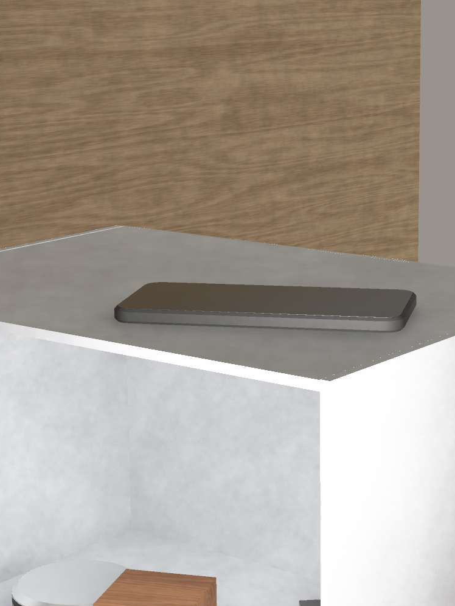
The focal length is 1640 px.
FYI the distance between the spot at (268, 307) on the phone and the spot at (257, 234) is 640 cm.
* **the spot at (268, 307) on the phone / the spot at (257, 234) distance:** 640 cm
